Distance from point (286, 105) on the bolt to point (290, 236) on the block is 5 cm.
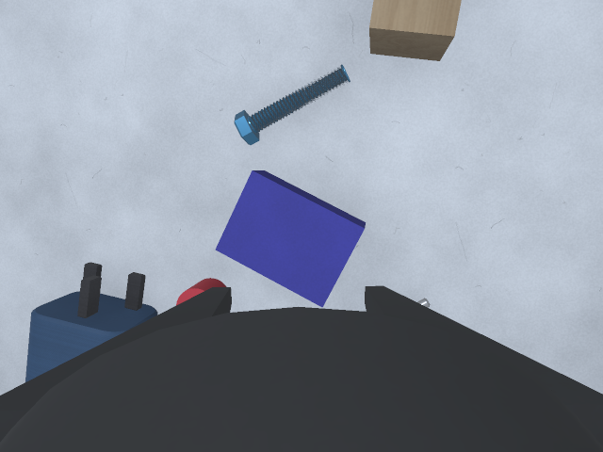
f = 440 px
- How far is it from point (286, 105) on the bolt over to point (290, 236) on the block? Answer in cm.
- 5 cm
